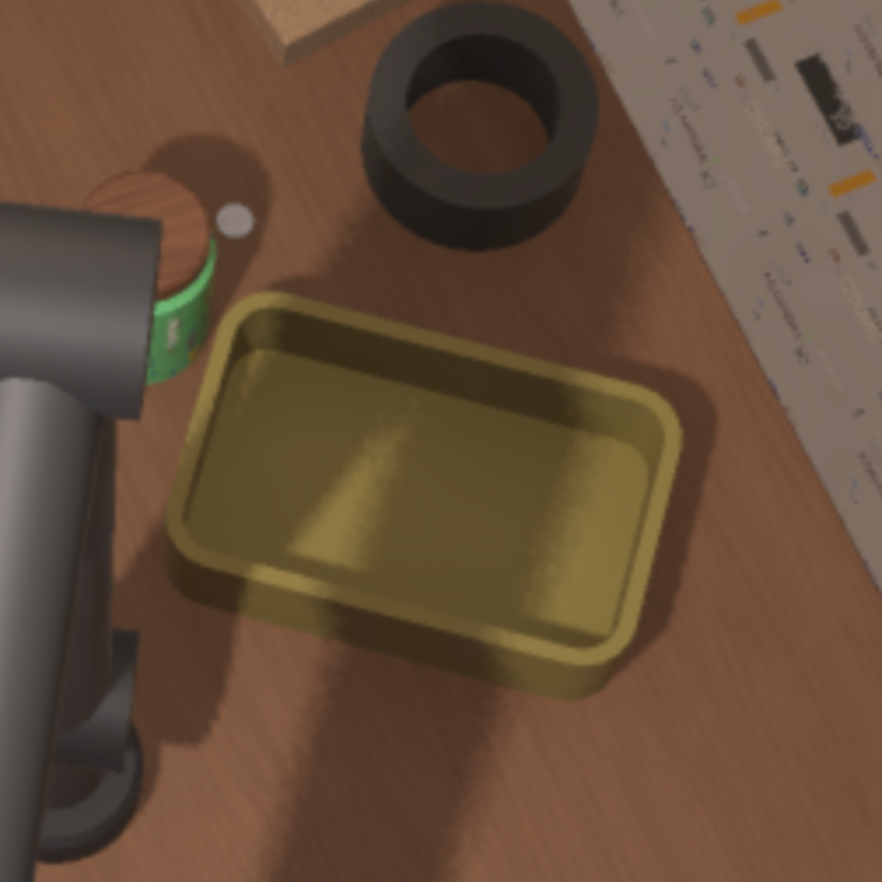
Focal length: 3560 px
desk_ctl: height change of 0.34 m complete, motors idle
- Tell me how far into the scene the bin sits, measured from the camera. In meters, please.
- 1.72 m
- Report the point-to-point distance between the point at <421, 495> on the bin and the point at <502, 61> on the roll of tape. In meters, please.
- 0.23 m
